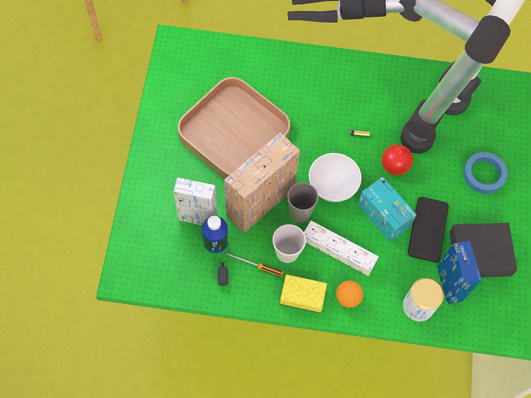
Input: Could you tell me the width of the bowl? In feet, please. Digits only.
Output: 0.4
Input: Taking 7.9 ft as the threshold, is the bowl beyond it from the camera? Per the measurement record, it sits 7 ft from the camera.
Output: no
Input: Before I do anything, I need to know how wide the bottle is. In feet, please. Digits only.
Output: 0.2
